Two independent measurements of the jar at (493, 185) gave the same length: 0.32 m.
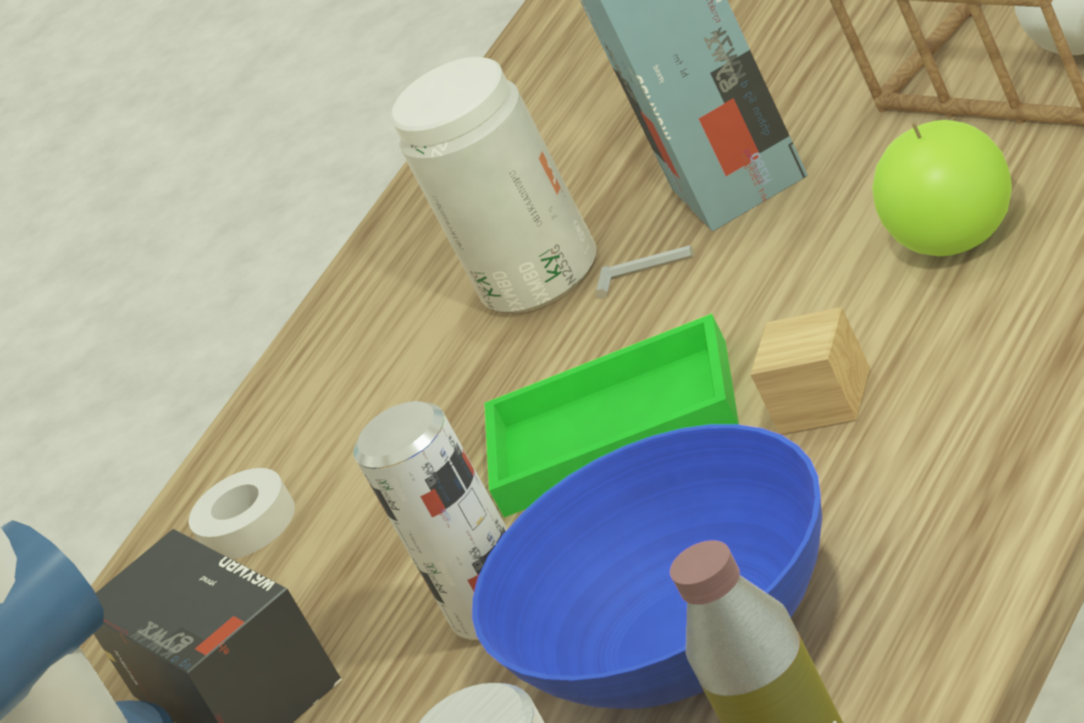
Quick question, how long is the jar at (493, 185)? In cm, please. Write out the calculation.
Real size = 32.0 cm (as stated)
Answer: 32.0 cm
